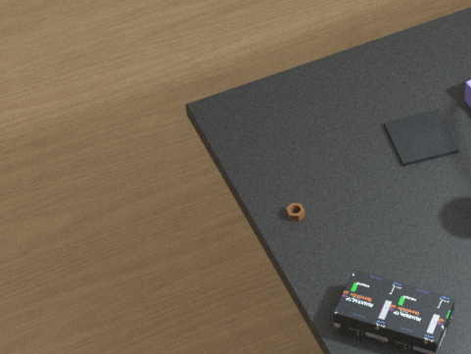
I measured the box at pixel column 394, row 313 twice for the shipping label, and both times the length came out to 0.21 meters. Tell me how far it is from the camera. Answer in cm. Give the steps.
Real span ≈ 21.0 cm (your figure)
Endpoints: (340, 297), (446, 328)
Span in the image = √((446 - 340)² + (328 - 297)²) = 110 px
Focal length ≈ 1490 px
Distance = focal length × real span / span in the image = 1490 × 21.0 / 110 = 284.5 cm
